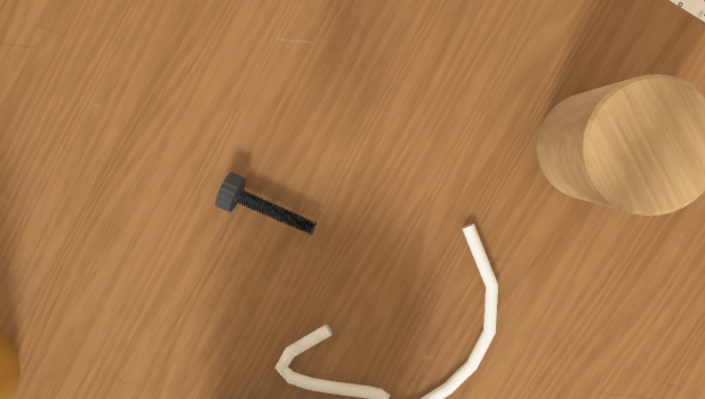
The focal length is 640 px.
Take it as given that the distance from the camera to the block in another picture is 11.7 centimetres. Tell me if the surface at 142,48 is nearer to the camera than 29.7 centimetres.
yes

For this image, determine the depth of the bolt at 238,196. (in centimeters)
24.4

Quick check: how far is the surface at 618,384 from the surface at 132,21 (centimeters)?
24

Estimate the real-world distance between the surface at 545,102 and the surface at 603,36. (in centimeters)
3.3

